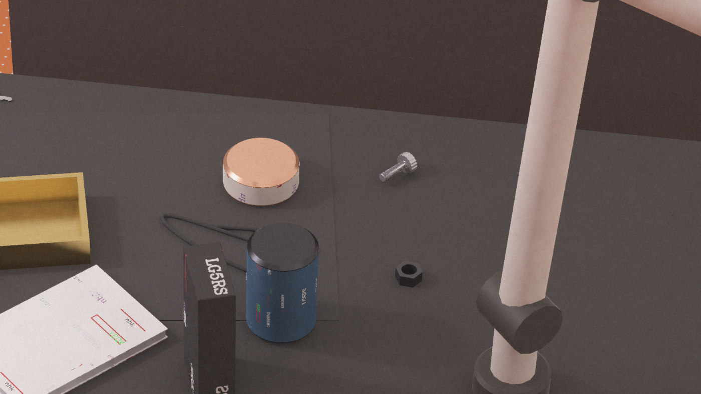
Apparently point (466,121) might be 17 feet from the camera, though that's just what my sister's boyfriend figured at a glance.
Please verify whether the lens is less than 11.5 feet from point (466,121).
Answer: Yep.
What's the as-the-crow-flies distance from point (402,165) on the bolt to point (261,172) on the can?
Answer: ~0.5 feet.
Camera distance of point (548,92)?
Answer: ~7.8 feet.
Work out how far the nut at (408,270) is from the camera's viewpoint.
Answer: ~9.1 feet.
